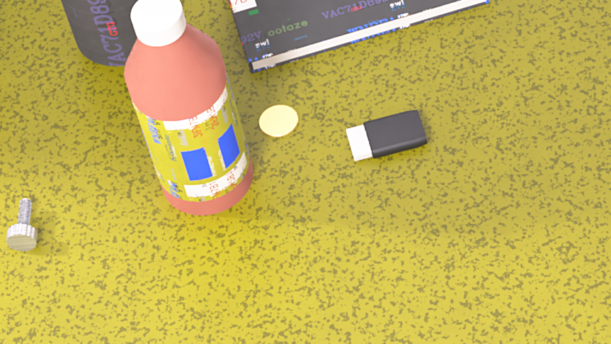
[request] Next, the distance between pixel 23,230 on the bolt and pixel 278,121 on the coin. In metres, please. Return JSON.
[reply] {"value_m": 0.18}
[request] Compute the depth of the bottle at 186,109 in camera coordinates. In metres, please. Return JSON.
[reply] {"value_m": 1.2}
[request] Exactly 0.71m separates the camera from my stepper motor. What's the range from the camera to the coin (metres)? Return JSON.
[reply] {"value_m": 1.32}
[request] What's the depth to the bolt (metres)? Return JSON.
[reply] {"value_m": 1.28}
